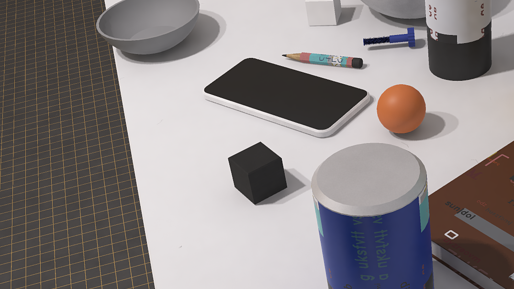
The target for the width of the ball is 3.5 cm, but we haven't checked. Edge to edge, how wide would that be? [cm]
4.2 centimetres.
